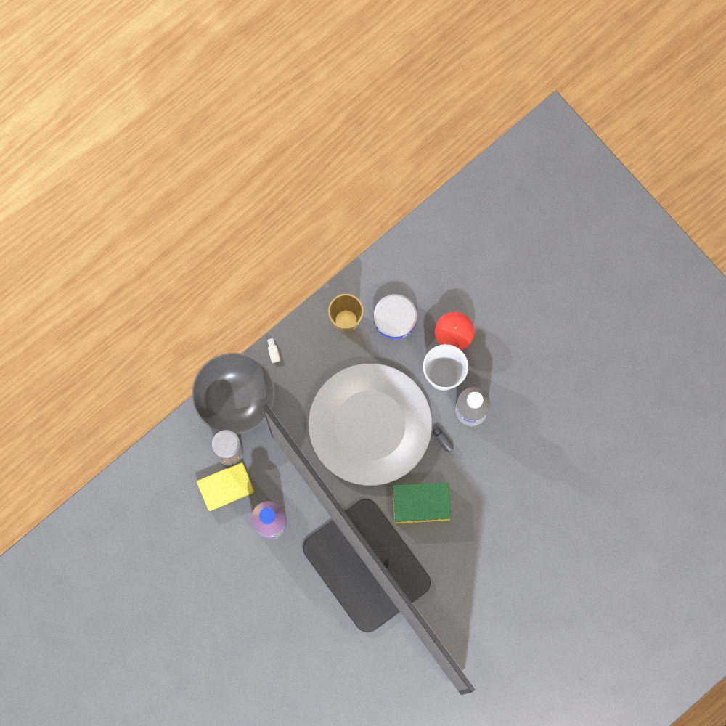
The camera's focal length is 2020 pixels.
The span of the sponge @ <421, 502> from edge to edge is 0.07 meters.
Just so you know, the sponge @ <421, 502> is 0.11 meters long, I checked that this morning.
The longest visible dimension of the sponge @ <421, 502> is 0.11 meters.
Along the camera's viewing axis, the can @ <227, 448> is 3.83 meters out.
